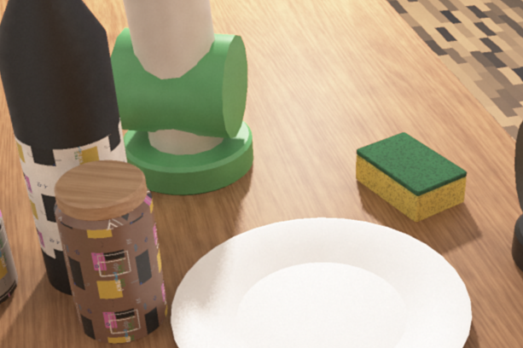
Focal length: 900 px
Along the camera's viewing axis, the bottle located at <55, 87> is 0.704 m out.
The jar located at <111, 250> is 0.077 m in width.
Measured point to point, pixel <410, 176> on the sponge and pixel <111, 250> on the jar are 0.349 m apart.
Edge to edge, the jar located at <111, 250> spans 0.077 m.
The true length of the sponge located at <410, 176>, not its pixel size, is 0.121 m.
